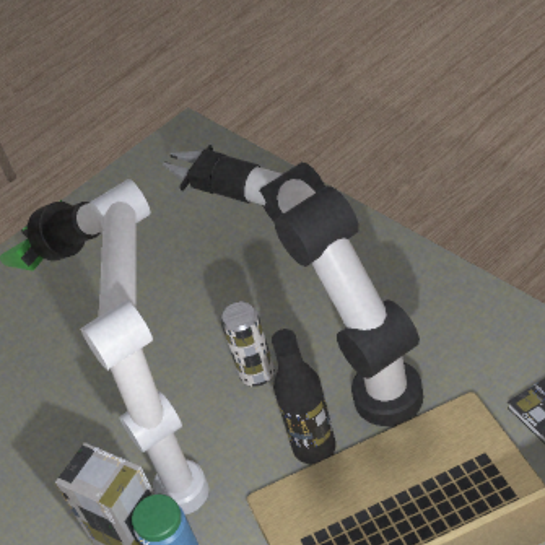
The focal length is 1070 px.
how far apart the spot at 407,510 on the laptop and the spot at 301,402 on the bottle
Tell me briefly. Roughly 0.19 metres in a straight line.
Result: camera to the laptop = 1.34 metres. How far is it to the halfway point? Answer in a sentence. That would be 0.67 metres.
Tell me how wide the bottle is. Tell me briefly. 0.05 metres wide.
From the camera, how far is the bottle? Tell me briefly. 1.34 metres from the camera.
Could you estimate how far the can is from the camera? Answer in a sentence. That's 1.47 metres.
